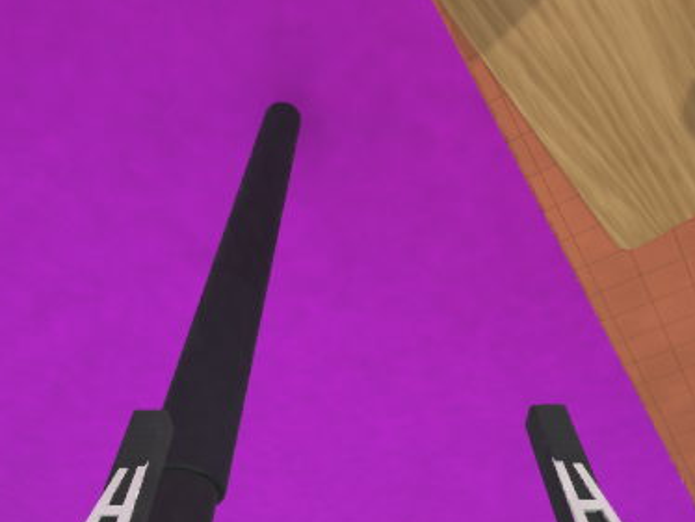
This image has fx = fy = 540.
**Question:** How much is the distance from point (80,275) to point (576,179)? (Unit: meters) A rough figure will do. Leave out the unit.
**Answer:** 1.58

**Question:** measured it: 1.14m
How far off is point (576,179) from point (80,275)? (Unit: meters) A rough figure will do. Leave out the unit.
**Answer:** 1.14

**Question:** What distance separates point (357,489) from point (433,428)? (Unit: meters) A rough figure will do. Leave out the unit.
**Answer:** 0.37

